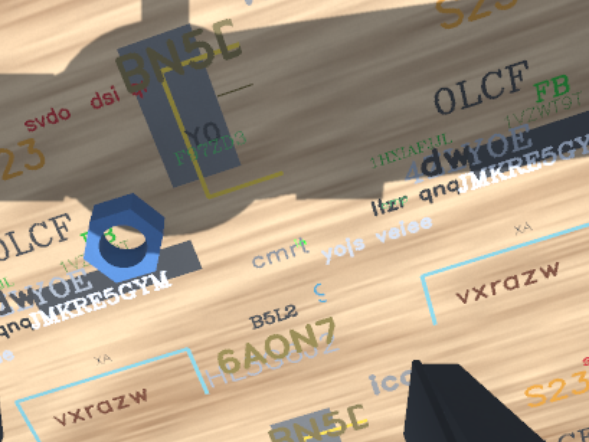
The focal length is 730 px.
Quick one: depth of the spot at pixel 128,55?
Approx. 233 mm.

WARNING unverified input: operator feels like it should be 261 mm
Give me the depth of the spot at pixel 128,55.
Approx. 233 mm.

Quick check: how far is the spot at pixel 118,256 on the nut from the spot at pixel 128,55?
Approx. 73 mm.

